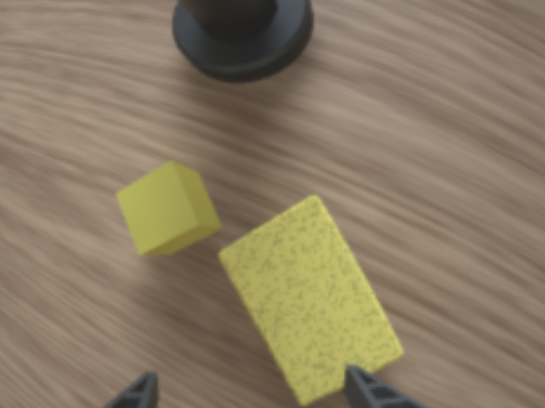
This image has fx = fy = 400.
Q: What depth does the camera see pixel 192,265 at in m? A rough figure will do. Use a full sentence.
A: The distance between the lens and pixel 192,265 is 0.24 meters.
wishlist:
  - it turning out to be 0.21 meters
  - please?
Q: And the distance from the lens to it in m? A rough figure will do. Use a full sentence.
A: Measured from the camera, pixel 192,265 is 0.24 meters away.
